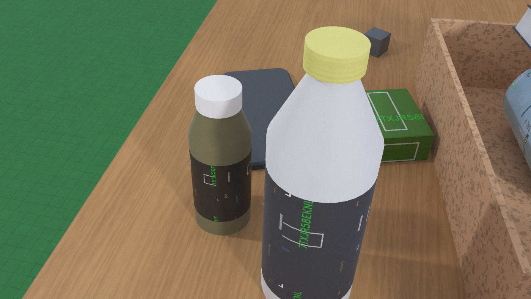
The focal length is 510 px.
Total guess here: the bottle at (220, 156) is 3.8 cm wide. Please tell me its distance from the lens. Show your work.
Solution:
Physical size ~ 4.1 cm
Opposite edges: (189, 155), (251, 155)
Apparent size = 251 - 189 = 62 px
Depth = focal length * physical size / apparent size = 510 * 4.1 / 62 = 33.7 cm
